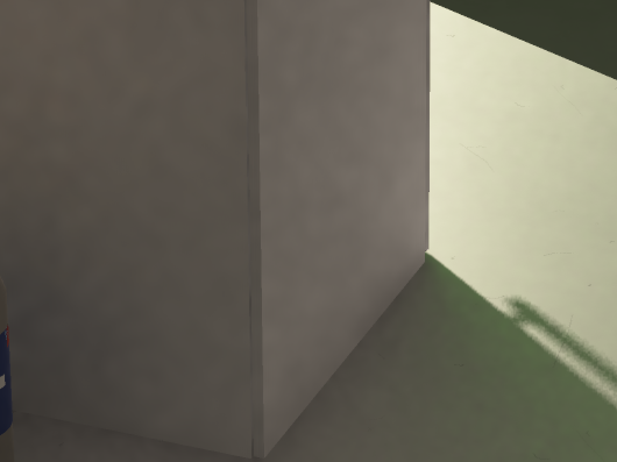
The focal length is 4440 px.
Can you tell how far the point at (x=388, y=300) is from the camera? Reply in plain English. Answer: In camera coordinates, the point at (x=388, y=300) has a depth of 10.5 ft.
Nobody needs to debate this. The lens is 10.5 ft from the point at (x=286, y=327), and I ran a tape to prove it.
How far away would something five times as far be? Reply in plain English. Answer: That comes to 52.5 ft.
